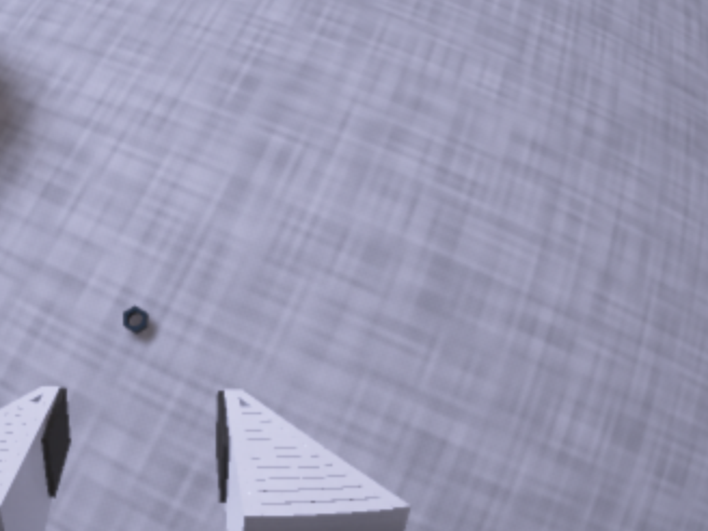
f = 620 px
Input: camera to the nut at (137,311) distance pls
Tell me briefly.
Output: Depth: 23.7 centimeters.
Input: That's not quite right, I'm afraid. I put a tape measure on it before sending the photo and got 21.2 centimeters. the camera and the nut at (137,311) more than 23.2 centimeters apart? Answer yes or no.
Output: no
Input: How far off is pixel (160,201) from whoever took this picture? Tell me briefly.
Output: The camera is 23 centimeters from pixel (160,201).
